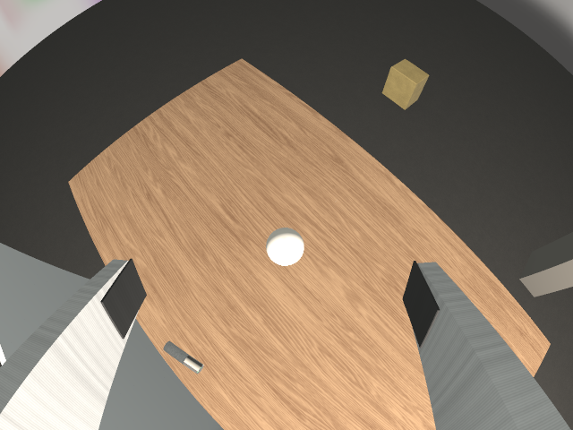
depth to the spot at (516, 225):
1312 millimetres.
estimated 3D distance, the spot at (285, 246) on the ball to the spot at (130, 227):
292 millimetres.
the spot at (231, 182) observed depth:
498 millimetres.
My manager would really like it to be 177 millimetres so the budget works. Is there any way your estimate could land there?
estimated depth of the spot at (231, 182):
498 millimetres.
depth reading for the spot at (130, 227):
466 millimetres.
